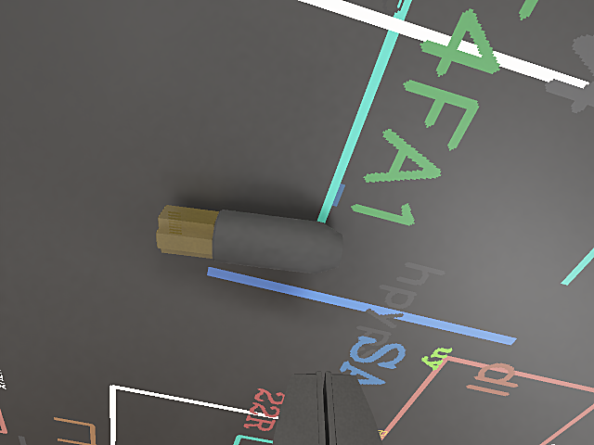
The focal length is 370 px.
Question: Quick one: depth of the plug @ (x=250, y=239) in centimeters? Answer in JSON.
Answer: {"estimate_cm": 9.6}

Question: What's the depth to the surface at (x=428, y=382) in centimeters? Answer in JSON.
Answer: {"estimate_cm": 14.9}

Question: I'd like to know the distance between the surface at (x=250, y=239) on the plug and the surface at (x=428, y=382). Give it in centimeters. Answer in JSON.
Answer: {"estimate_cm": 10.2}

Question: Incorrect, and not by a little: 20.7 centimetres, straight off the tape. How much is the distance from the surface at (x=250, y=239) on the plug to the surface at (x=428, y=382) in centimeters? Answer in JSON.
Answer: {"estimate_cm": 20.7}

